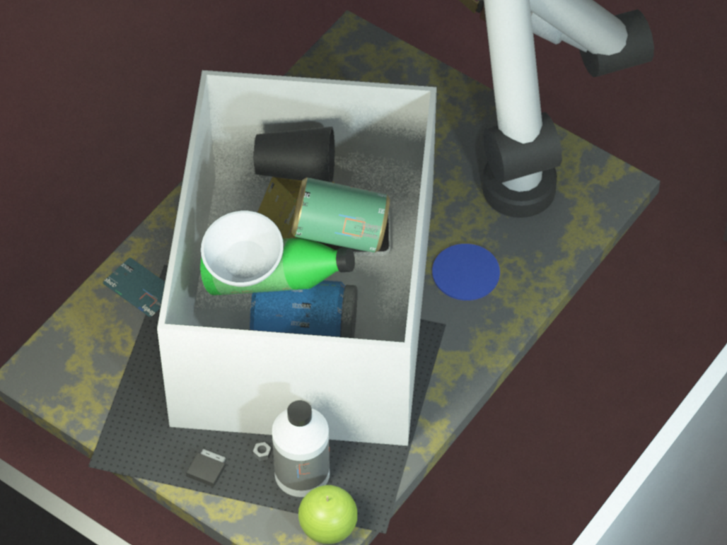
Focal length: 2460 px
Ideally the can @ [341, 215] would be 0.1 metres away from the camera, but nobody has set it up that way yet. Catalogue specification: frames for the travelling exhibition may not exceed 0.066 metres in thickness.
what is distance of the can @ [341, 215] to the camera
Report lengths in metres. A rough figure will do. 3 metres
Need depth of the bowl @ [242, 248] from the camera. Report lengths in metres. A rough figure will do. 3.1 metres
